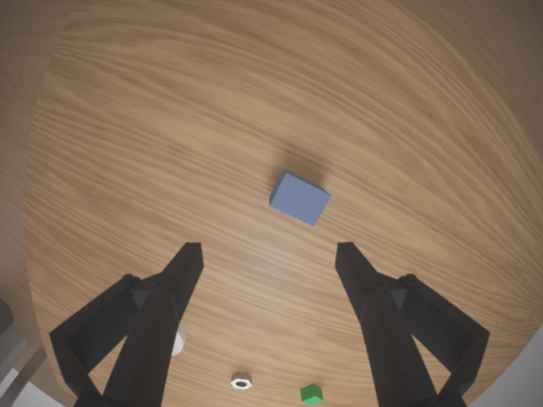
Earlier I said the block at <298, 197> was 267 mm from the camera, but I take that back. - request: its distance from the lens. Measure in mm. 233 mm
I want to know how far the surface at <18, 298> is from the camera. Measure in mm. 1241 mm
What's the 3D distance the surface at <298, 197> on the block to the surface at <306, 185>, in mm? 14 mm
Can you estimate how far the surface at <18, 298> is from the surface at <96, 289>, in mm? 2344 mm
